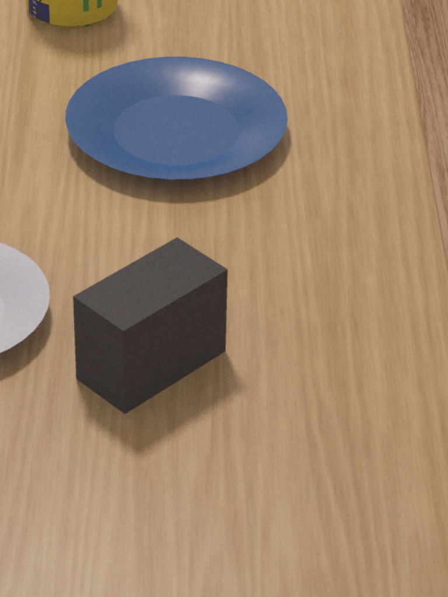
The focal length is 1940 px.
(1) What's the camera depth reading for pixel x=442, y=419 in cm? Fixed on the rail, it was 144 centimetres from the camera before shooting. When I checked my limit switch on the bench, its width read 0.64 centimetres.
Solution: 144 centimetres from the camera.
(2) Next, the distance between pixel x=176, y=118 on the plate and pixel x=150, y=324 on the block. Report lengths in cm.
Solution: I get 38 centimetres.
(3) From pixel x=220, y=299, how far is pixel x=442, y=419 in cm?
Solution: It comes to 19 centimetres.
